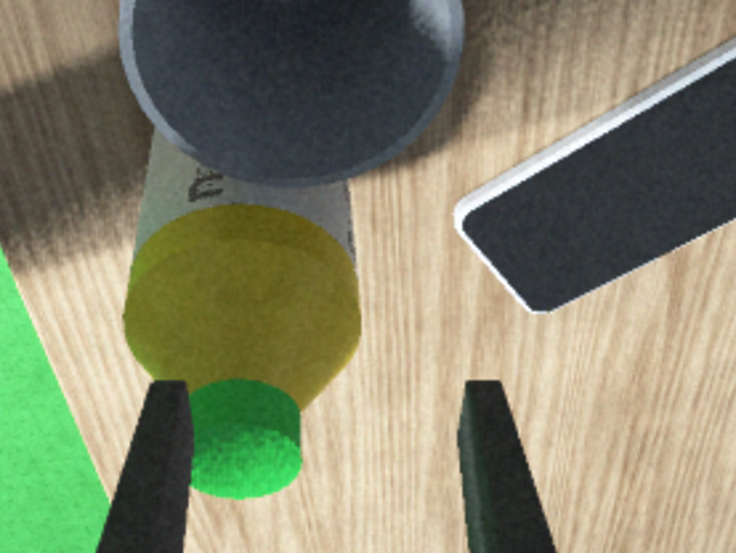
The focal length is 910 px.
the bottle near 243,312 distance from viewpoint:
216 mm.
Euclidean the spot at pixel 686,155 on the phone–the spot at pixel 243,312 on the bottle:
187 mm.
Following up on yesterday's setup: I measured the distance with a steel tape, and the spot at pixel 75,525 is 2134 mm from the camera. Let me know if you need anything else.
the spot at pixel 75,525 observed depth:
2134 mm.
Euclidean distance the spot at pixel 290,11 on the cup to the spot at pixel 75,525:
2090 mm.
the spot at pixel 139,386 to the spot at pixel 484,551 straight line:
314 mm.
